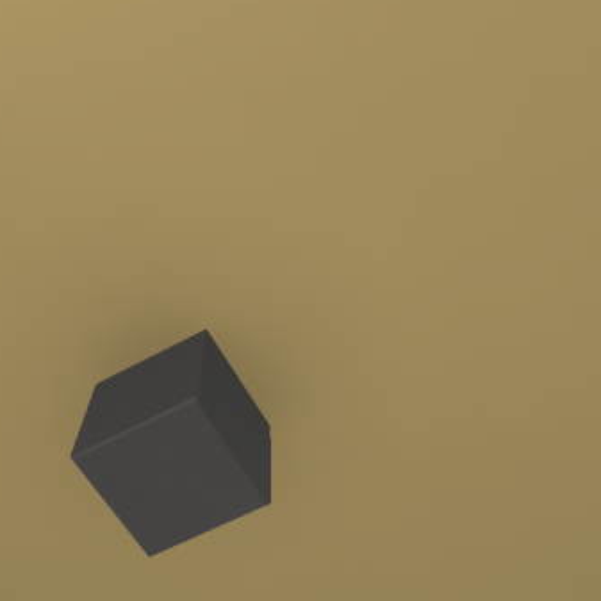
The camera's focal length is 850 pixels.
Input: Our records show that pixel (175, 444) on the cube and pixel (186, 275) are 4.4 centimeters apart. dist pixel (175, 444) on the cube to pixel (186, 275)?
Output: 4.4 centimeters
